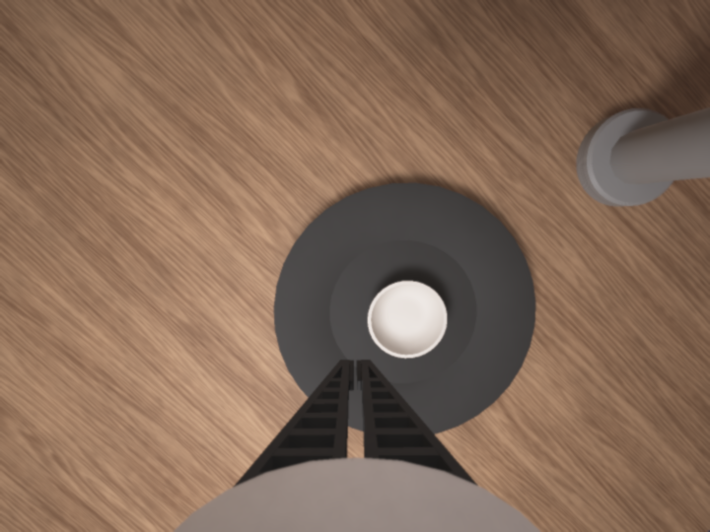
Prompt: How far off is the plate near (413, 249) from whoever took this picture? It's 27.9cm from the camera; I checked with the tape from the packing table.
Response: 27.9cm.

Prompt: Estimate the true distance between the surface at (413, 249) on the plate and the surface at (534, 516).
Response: Approximately 25cm.

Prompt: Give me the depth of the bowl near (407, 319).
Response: Approximately 28.3cm.

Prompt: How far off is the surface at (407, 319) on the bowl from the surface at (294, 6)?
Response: Approximately 24.1cm.

